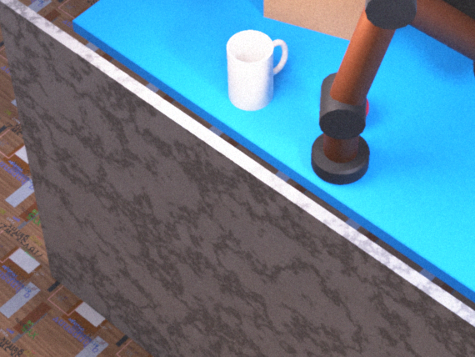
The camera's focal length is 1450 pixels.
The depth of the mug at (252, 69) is 2.34 m.
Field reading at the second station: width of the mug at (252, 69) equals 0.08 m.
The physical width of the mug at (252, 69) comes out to 0.08 m.
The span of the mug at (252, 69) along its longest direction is 0.13 m.
